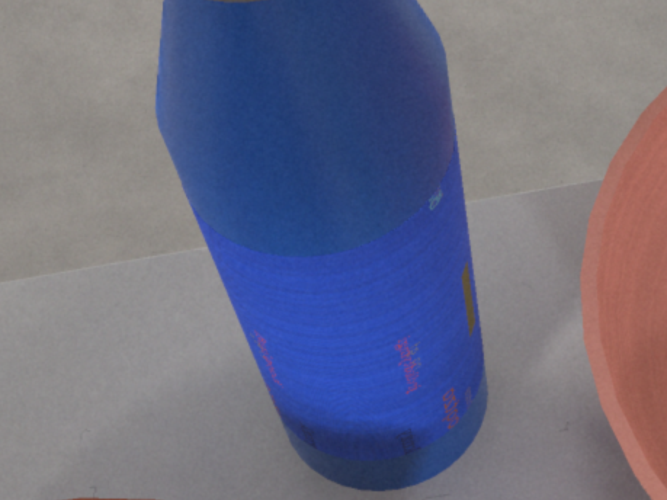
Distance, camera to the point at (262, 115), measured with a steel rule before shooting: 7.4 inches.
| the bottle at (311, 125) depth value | 7.4 inches |
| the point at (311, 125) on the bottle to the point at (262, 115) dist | 0.3 inches |
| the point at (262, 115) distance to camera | 7.4 inches |
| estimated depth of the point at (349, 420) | 10 inches |
